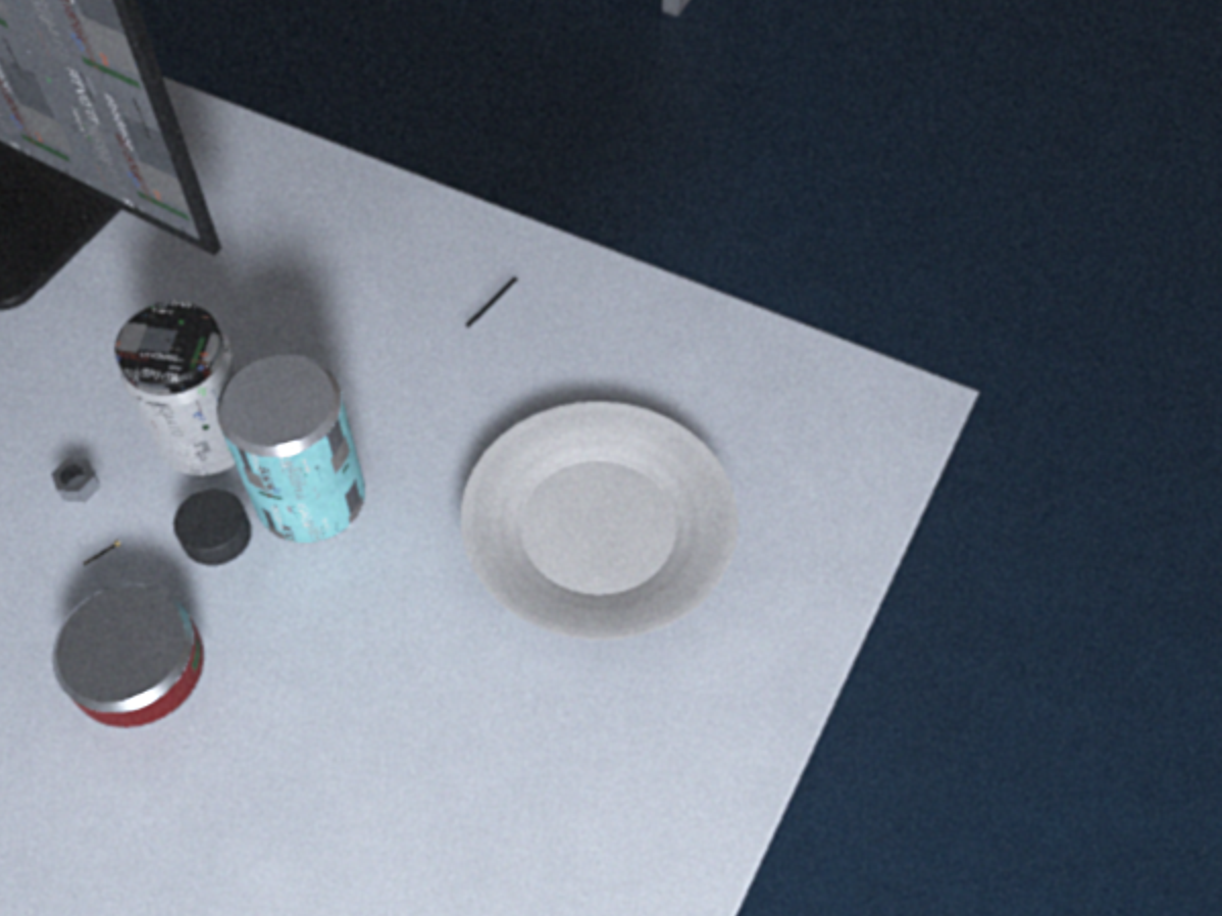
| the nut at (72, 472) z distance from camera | 82.4 cm |
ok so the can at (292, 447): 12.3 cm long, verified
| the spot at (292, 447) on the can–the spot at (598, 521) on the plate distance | 20.7 cm |
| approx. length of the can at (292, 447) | 12.3 cm |
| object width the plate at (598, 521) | 17.5 cm |
